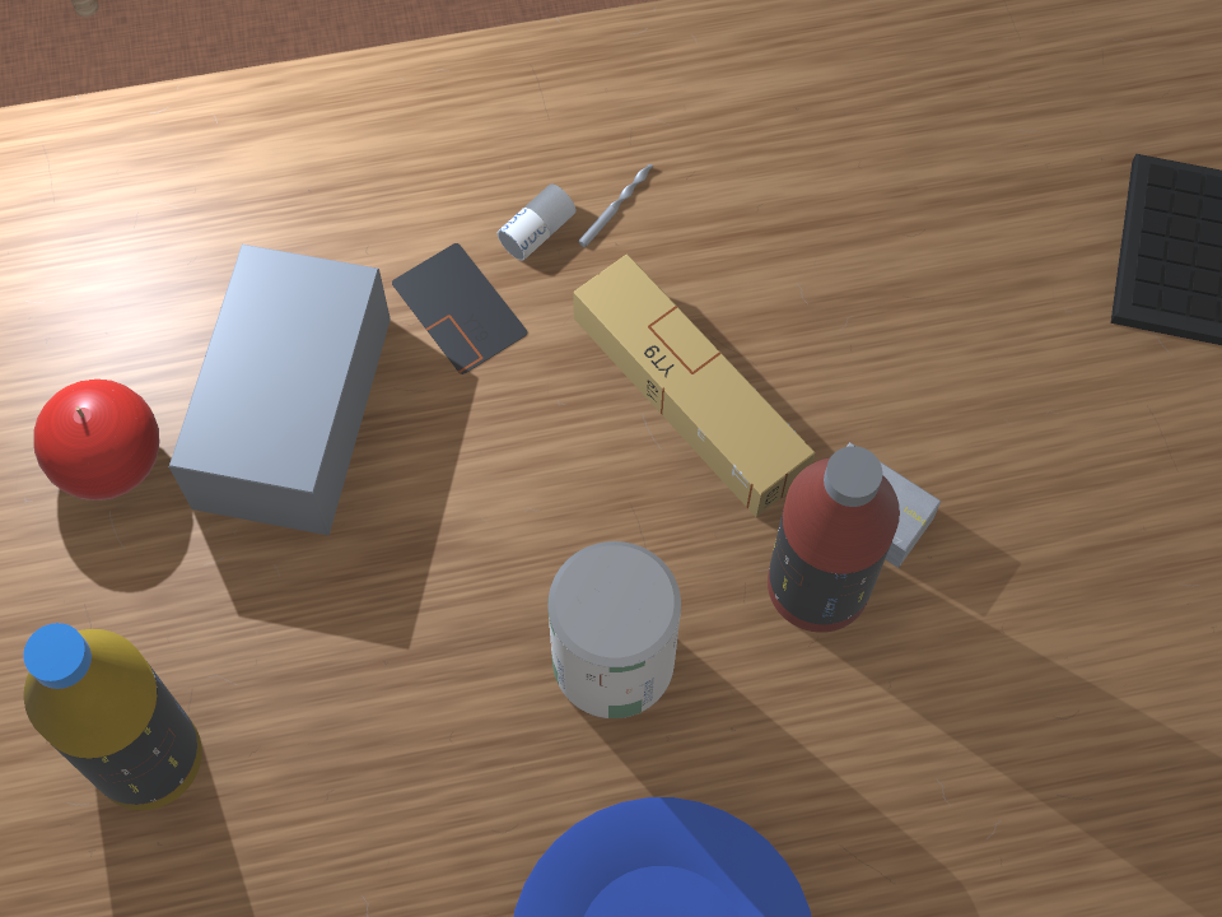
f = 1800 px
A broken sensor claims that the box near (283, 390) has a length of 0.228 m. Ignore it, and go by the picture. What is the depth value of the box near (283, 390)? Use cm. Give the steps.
Physical size ≈ 17.0 cm
Endpoints: (244, 518), (318, 257)
Apparent size = √((318 - 244)² + (518 - 257)²) = 271 px
Depth = focal length · physical size / apparent size = 1800 · 17.0 / 271 = 112.9 cm
